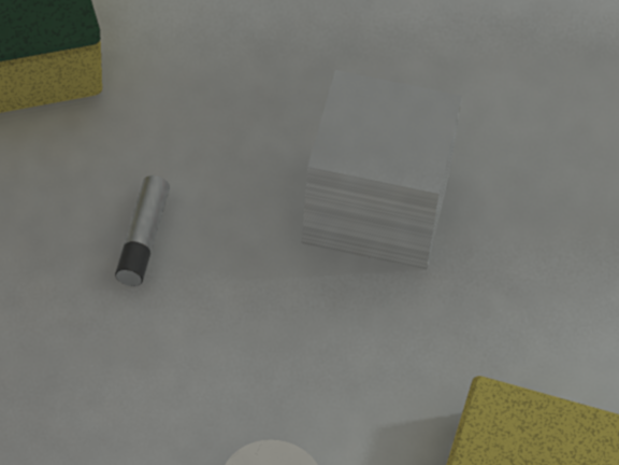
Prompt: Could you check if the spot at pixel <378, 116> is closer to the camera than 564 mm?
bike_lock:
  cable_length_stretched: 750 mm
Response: no

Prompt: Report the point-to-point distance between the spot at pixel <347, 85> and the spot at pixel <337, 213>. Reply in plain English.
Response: Close to 47 mm.

